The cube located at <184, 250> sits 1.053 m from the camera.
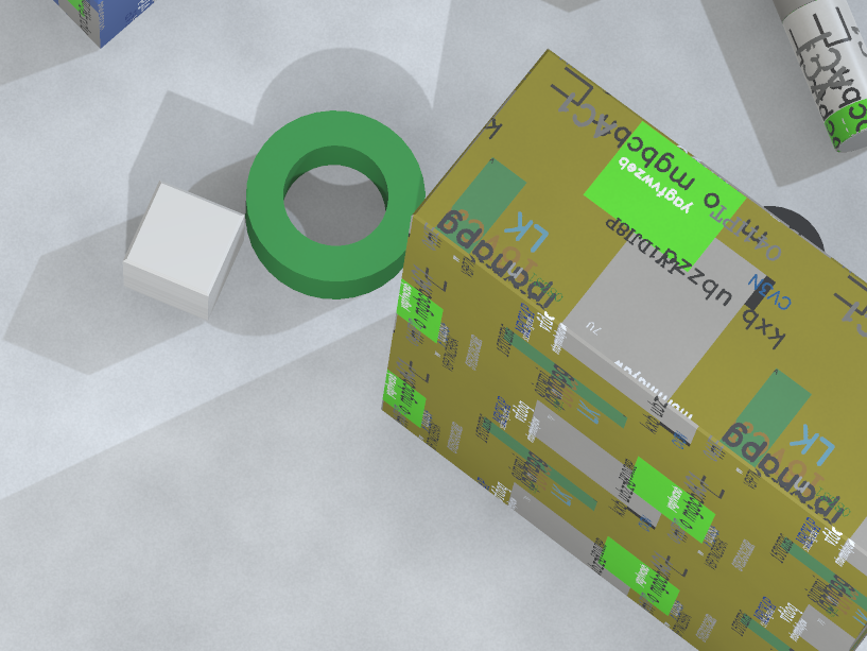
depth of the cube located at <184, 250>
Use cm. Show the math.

Distance = 105.3 cm, as given
So the depth is 105.3 cm.
